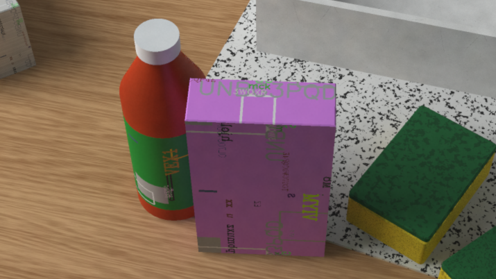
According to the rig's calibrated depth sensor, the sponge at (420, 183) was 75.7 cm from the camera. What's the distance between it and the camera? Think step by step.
Distance = 75.7 cm (as stated)
So the depth is 75.7 cm.
